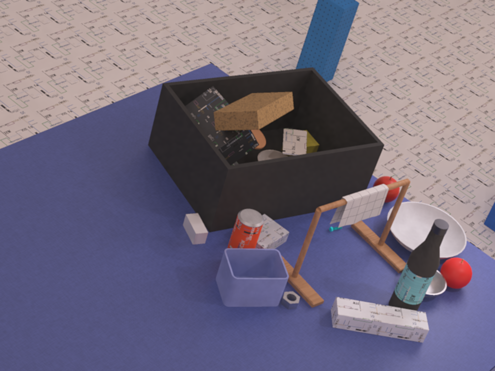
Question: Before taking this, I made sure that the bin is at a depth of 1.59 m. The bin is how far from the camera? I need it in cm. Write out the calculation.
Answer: Depth = 159.0 cm (from the question)
Answer: 159.0 cm
